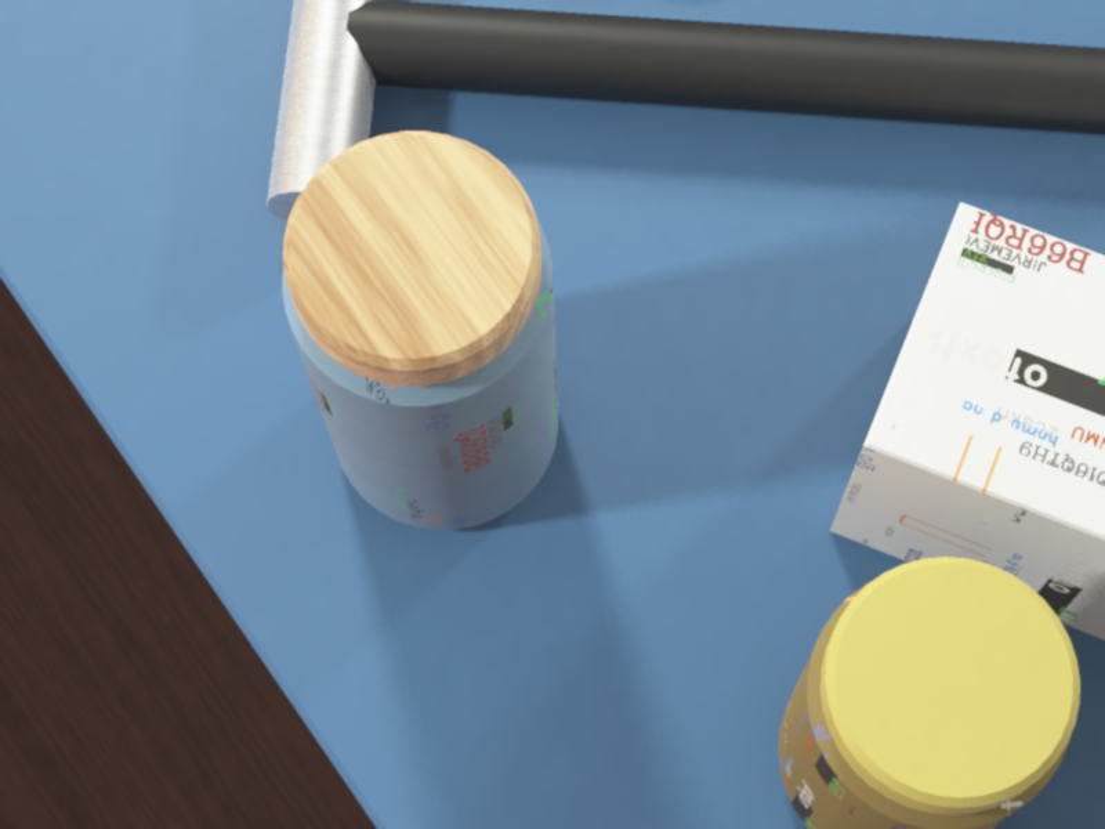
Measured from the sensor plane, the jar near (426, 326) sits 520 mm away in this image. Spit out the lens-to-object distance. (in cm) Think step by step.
Depth = 52.0 cm, as given
So the depth is 52.0 cm.
